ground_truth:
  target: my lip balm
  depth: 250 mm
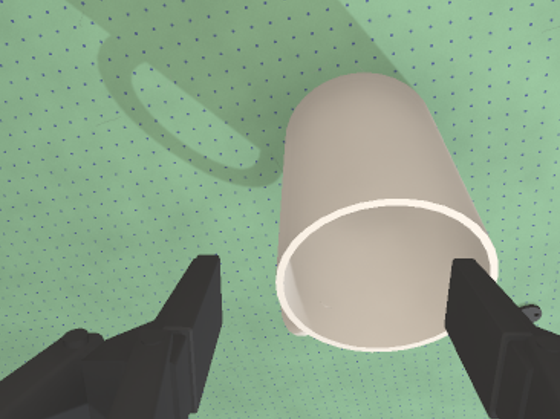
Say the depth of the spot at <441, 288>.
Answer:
216 mm.
